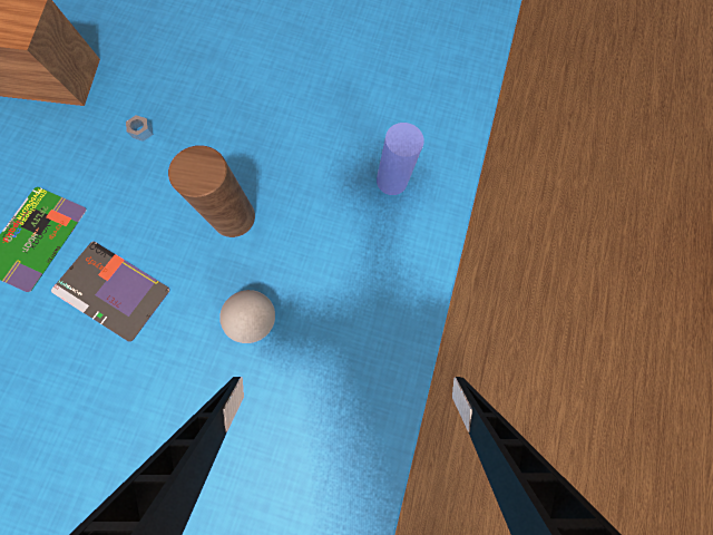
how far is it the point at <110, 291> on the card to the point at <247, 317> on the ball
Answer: I'd say 138 mm.
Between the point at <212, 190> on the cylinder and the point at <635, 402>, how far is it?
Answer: It's about 1481 mm.
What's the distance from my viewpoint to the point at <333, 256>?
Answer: Approximately 319 mm.
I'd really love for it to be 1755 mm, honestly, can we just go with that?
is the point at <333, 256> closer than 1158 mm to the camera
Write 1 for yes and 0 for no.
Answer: 1
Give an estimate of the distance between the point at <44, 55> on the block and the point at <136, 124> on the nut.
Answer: That's roughly 79 mm.
